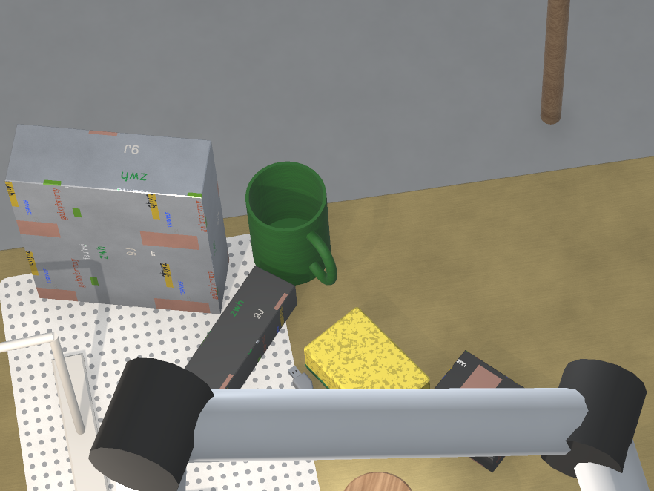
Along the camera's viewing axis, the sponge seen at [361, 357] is 2.3 m out.
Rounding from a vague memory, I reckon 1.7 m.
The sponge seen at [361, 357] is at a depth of 2.3 m.
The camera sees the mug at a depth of 2.4 m.
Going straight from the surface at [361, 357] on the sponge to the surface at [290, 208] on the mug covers 0.2 m.
